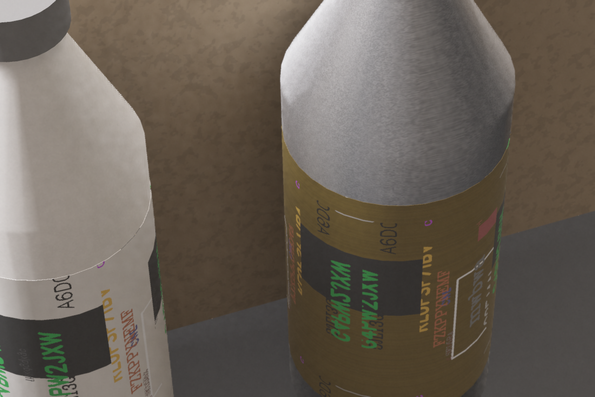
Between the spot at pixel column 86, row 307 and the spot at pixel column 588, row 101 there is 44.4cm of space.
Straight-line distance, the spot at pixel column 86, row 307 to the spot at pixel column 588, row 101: 44.4cm.
